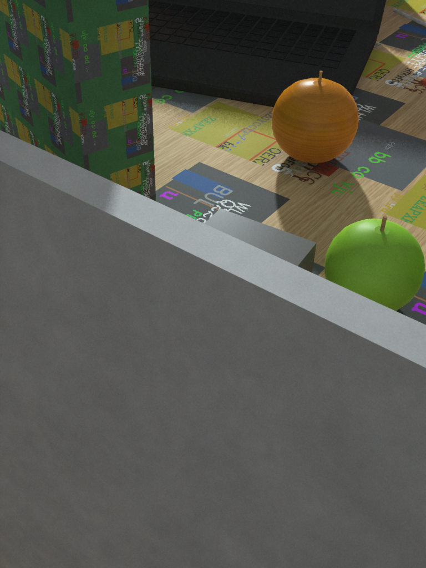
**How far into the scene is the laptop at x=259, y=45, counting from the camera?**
0.755 meters

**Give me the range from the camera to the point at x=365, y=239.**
0.421 meters

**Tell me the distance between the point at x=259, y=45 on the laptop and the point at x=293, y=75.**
0.08 meters

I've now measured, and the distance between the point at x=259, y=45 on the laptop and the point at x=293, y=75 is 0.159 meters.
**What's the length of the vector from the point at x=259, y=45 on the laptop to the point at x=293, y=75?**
0.159 meters

